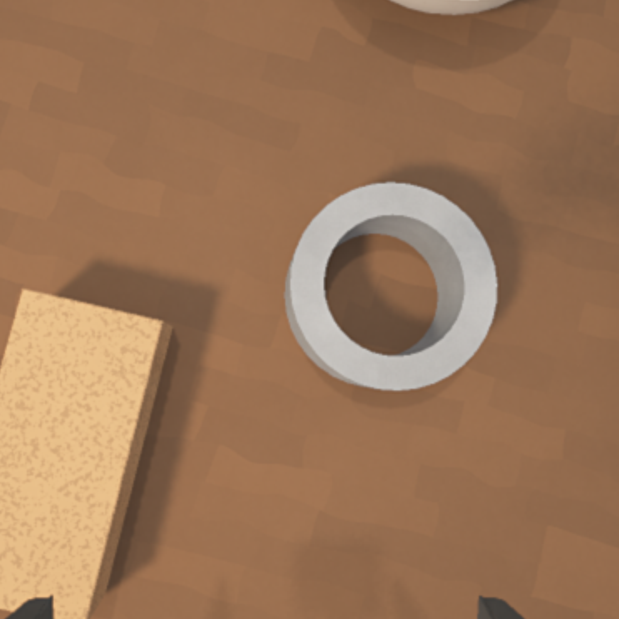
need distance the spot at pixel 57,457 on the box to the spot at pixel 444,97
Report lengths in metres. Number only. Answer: 0.31
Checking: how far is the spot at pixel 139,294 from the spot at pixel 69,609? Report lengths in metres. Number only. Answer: 0.17
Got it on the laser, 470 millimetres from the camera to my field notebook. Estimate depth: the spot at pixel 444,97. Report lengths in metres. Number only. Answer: 0.406
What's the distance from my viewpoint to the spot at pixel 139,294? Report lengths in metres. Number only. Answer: 0.376
